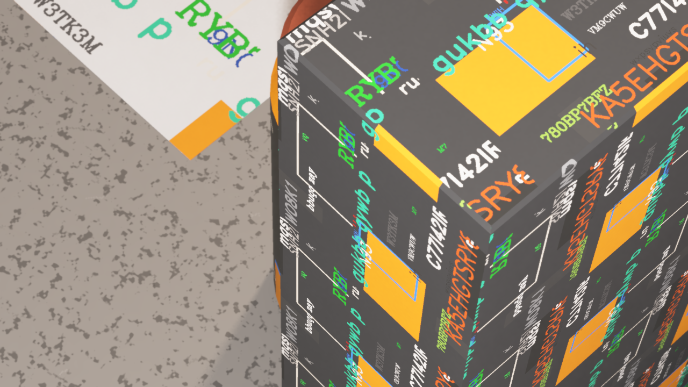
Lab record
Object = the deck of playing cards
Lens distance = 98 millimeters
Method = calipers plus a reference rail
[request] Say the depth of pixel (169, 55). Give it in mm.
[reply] 631 mm
